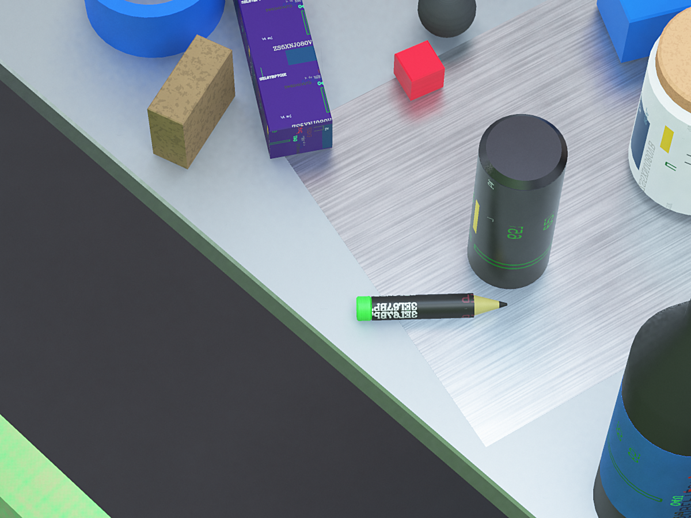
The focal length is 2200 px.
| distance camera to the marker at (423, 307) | 139 centimeters. |
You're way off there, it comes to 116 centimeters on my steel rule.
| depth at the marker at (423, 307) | 116 centimeters. |
